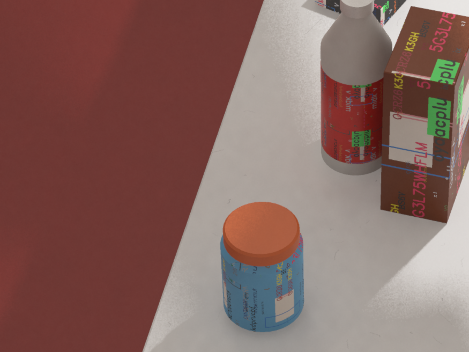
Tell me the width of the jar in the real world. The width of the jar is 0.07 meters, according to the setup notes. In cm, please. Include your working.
Actual size ≈ 7.0 cm (from the question)
Answer: 7.0 cm
